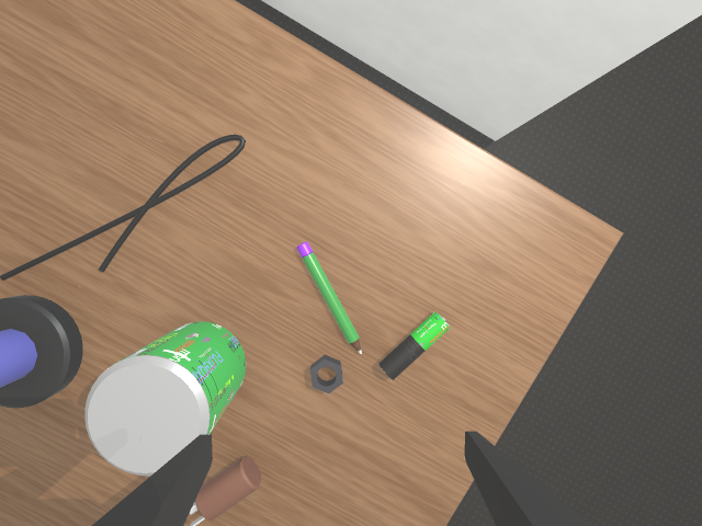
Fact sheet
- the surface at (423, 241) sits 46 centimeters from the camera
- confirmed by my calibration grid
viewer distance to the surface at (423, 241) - 46 centimeters
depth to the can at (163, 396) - 31.6 centimeters
